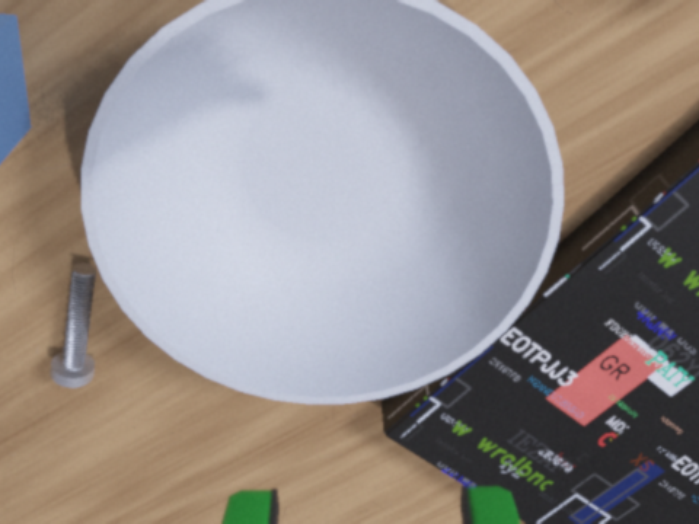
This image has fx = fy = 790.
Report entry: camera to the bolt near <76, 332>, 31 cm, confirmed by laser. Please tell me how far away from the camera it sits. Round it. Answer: 31 cm
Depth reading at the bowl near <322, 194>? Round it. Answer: about 29 cm
